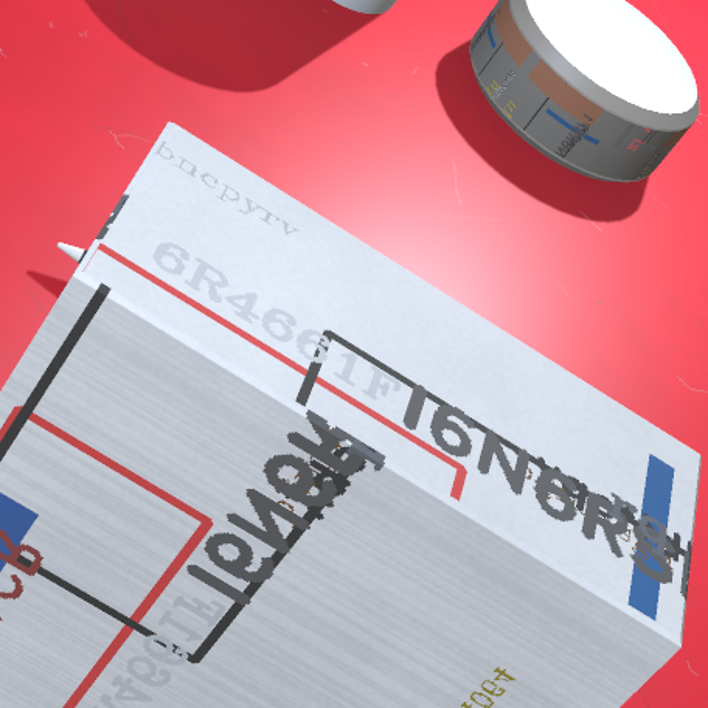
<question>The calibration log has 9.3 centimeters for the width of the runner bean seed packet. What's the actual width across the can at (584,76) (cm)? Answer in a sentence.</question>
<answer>The physical width of the can at (584,76) comes out to 8.3 centimeters.</answer>
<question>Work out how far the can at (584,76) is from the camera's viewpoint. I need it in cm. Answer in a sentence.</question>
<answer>The range from the camera to the can at (584,76) is 69.9 centimeters.</answer>
